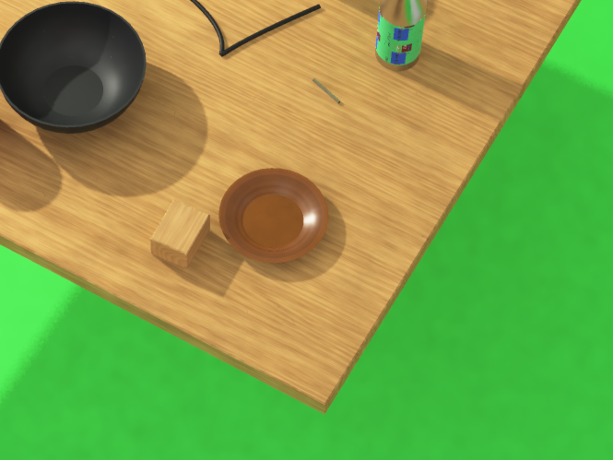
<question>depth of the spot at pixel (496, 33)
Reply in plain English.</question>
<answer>It's about 3.24 meters away.</answer>
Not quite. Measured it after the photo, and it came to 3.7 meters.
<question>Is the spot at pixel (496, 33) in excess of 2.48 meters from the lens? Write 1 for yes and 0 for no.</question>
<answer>1</answer>
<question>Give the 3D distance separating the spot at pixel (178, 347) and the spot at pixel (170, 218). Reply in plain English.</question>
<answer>0.9 meters</answer>
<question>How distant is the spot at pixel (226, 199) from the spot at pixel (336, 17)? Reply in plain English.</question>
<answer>Straight line: 0.38 meters.</answer>
